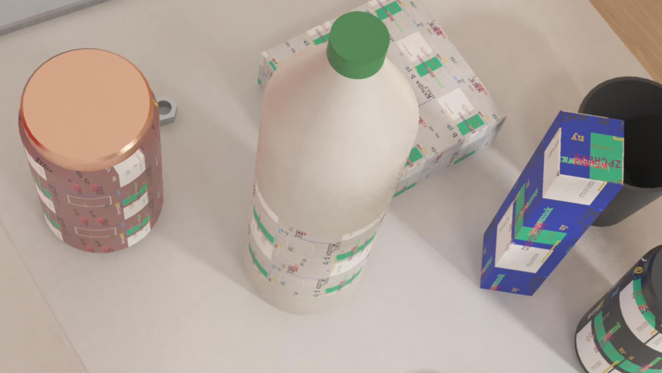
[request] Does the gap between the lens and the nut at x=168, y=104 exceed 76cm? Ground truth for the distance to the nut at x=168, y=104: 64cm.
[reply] No.
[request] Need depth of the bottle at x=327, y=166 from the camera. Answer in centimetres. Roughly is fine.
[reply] 45cm.
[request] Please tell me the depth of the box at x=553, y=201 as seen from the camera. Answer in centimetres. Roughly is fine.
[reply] 51cm.
